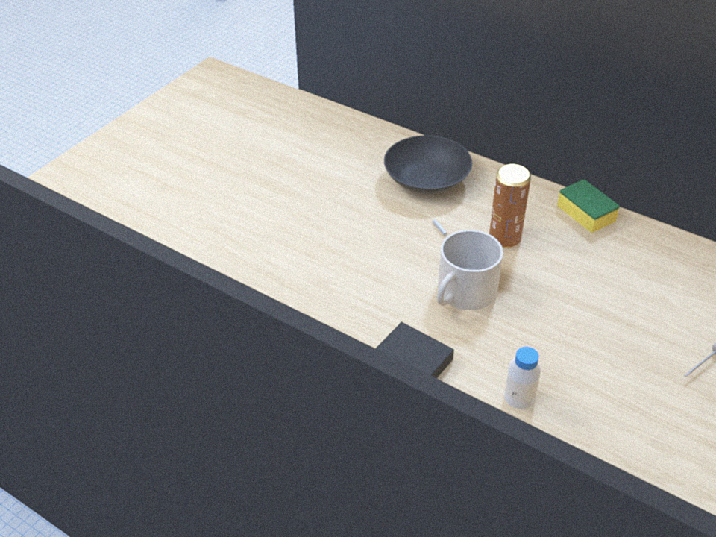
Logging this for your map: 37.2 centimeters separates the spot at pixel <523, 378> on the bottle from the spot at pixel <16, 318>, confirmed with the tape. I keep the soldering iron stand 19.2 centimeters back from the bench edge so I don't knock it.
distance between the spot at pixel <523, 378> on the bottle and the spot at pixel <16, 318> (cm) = 37.2
